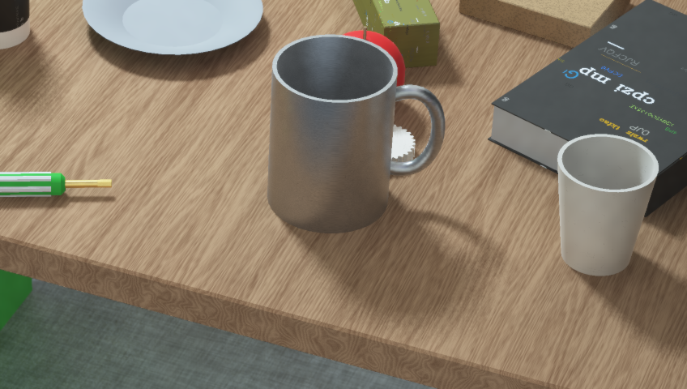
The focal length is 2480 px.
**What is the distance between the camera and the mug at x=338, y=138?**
1.69 m.

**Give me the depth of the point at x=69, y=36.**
1.93 m.

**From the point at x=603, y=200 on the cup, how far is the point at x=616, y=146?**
0.06 m.

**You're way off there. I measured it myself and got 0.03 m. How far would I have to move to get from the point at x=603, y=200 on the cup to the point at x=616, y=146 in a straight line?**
0.03 m.

